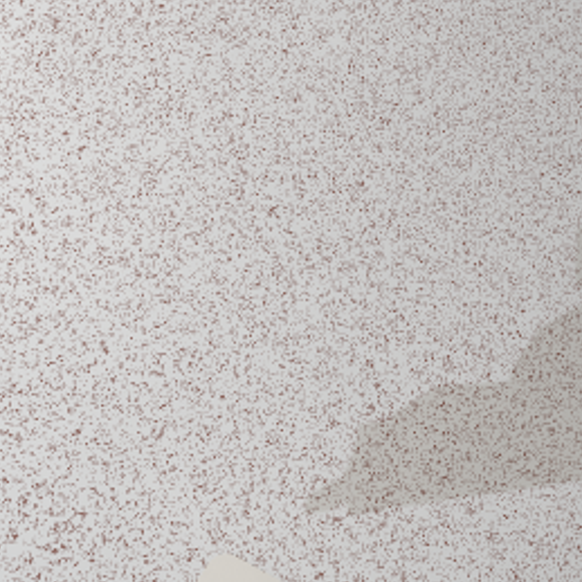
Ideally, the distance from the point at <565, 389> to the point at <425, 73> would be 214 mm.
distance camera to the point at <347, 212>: 253 mm
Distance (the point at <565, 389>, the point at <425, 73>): 196 mm
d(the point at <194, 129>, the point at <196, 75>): 30 mm
